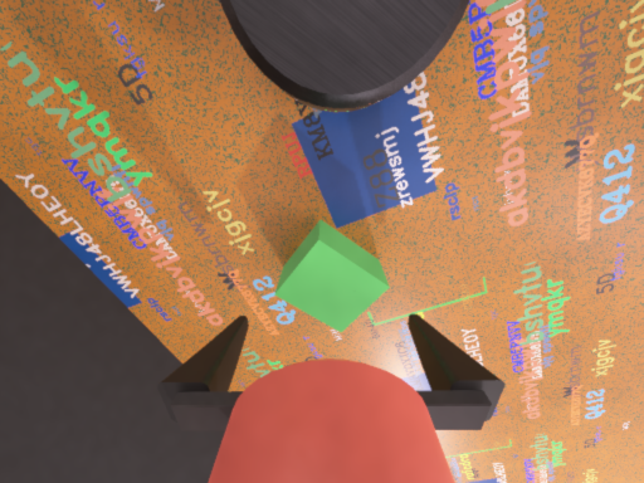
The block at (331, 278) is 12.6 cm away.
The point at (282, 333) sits 18.4 cm from the camera.
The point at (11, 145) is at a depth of 12.8 cm.
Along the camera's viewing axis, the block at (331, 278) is 12.6 cm out.
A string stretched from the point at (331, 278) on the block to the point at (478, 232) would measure 9.5 cm.
